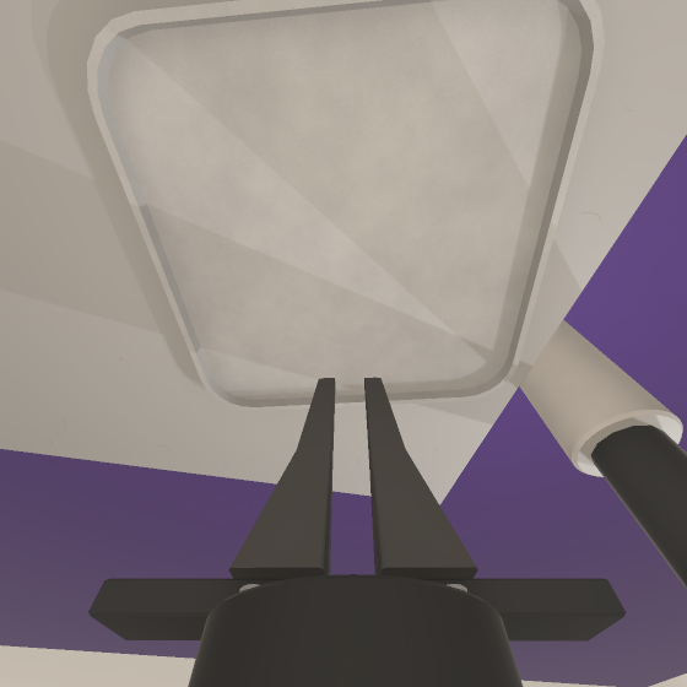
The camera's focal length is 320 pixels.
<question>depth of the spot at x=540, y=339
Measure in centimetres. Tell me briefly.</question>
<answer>The spot at x=540, y=339 is at a depth of 24.9 centimeters.</answer>
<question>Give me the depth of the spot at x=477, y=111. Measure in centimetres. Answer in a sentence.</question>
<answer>Along the camera's viewing axis, the spot at x=477, y=111 is 16.9 centimeters out.</answer>
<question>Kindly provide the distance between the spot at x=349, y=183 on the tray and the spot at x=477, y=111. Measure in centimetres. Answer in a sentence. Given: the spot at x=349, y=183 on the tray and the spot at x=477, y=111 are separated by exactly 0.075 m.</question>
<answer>As the crow flies, the spot at x=349, y=183 on the tray to the spot at x=477, y=111 is 7.5 centimeters.</answer>
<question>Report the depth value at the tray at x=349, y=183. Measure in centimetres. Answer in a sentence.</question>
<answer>The camera is separated from the tray at x=349, y=183 by 18.7 centimeters.</answer>
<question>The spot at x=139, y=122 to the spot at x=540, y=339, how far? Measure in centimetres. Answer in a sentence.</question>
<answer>A straight line from the spot at x=139, y=122 to the spot at x=540, y=339 would be 29.4 centimeters long.</answer>
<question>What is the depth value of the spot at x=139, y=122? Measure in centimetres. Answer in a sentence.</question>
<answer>The camera is separated from the spot at x=139, y=122 by 17.1 centimeters.</answer>
